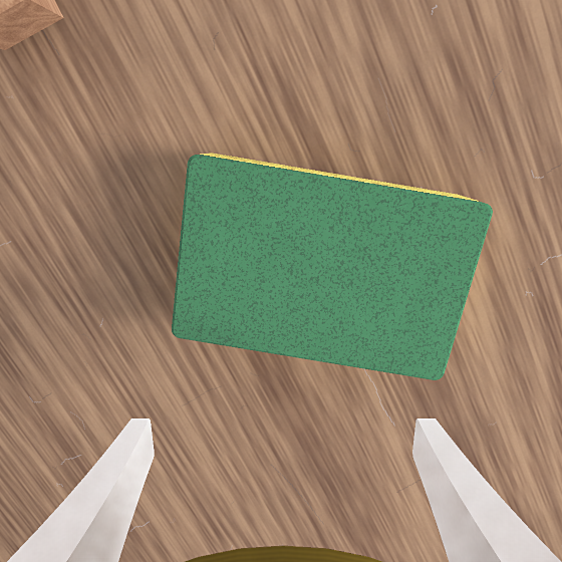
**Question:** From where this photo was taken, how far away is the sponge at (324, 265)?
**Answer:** about 15 centimeters

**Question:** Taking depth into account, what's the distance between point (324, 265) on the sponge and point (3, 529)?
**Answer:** about 21.5 centimeters

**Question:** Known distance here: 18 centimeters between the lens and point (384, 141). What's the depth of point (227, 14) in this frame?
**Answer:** about 16.9 centimeters

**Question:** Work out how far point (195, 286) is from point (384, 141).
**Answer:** about 9.5 centimeters

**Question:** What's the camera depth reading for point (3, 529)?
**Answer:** about 24.7 centimeters

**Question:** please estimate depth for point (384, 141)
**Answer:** 18 centimeters

